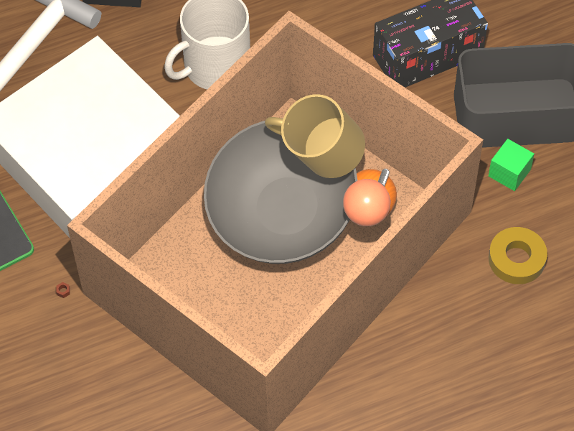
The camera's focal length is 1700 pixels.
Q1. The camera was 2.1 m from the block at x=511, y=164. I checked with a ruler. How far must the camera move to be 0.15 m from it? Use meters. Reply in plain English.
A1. That comes to 1.95 m.

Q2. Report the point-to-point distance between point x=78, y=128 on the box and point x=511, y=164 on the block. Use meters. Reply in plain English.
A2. Straight line: 0.54 m.

